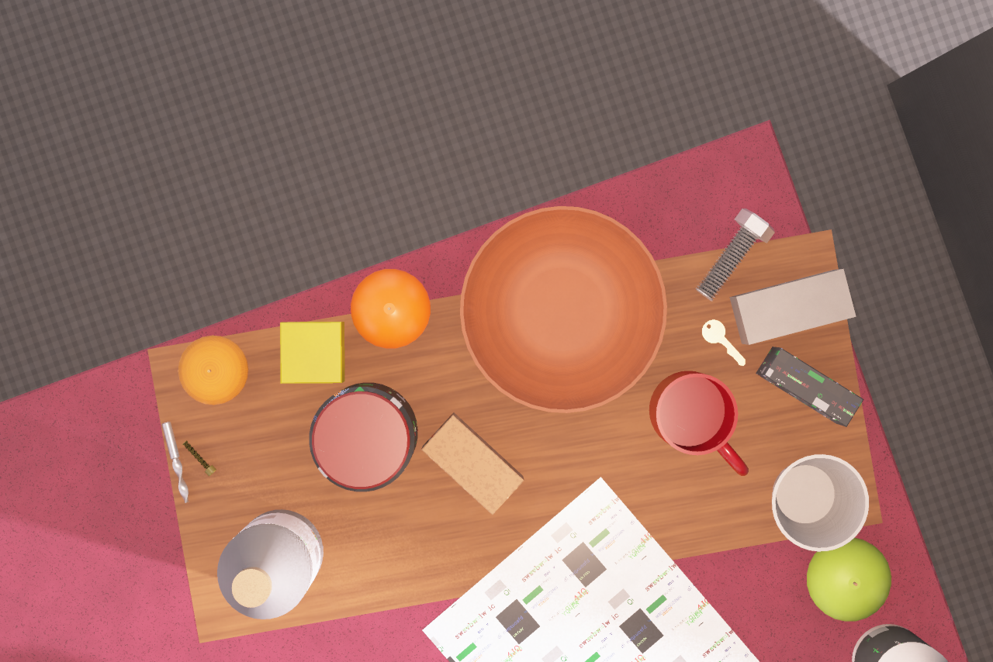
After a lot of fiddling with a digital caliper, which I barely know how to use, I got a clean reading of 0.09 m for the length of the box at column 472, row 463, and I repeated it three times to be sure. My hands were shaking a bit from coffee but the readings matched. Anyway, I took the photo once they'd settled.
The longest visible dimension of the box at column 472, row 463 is 0.09 m.
